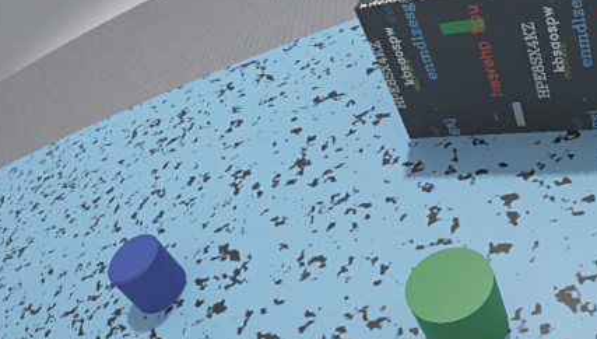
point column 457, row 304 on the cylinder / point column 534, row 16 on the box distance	5.7 inches
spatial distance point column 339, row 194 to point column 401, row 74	3.2 inches
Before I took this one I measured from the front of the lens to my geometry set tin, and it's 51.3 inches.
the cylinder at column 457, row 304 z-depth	8.2 inches
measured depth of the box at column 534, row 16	10 inches
